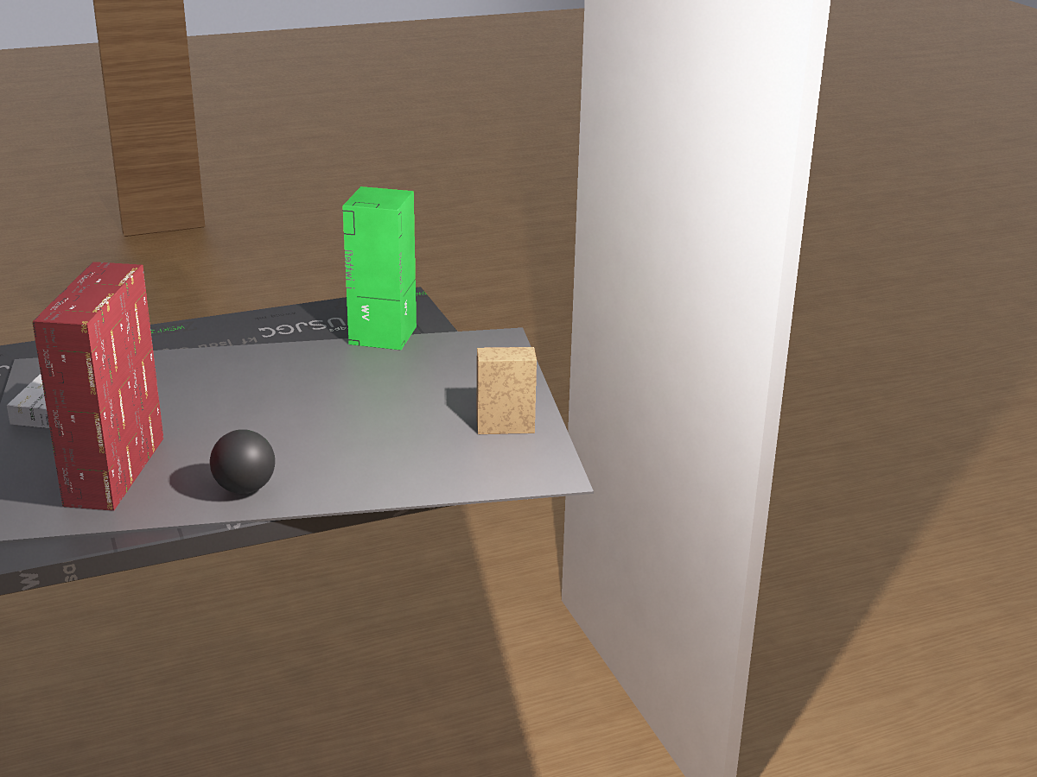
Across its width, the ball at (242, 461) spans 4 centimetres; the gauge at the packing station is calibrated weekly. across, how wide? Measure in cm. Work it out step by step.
True span ≈ 4.0 cm, as given
So the width is 4.0 cm.
